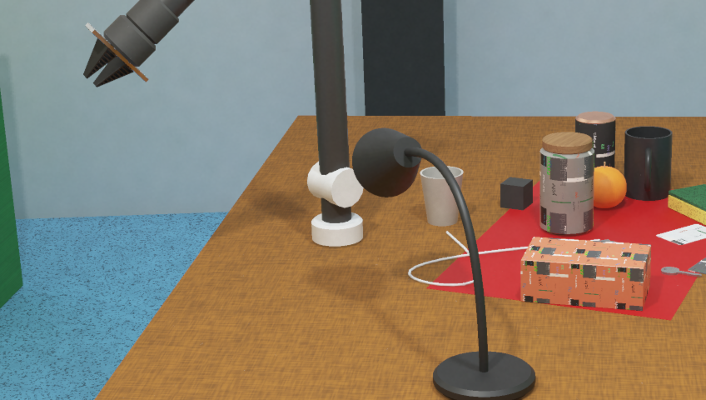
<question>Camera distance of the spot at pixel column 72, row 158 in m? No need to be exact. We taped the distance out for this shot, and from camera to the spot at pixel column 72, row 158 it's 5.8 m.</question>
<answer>The z-distance from the camera to the spot at pixel column 72, row 158 is 5.8 m.</answer>
